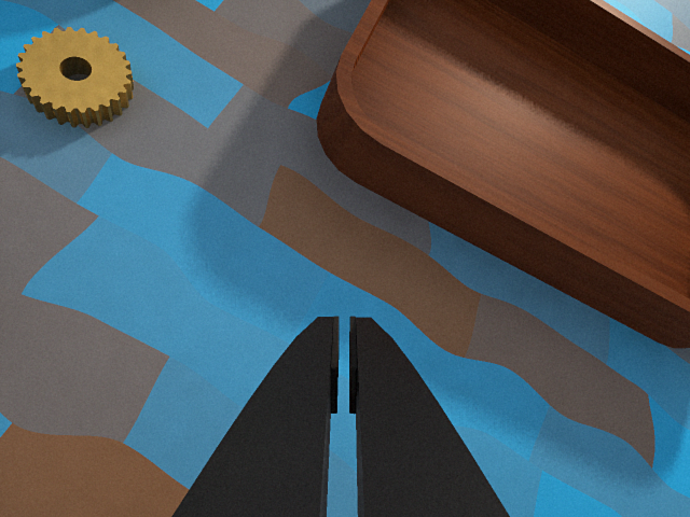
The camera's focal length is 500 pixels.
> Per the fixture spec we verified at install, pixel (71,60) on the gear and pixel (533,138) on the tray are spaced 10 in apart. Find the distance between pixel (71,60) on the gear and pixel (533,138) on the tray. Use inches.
10 in
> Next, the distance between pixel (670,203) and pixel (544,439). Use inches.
7.4 in
